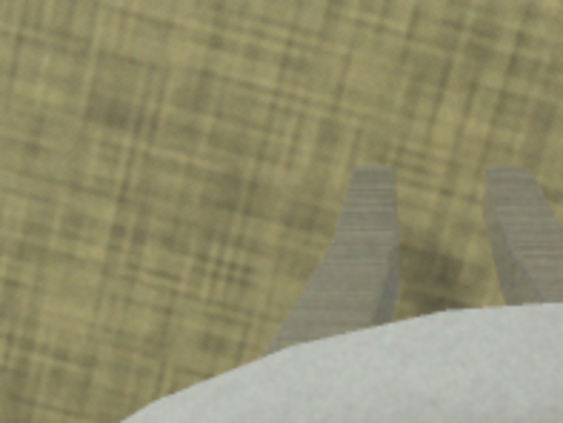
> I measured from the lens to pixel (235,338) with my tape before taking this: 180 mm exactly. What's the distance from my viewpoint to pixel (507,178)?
roughly 143 mm
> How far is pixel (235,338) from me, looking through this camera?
180 mm
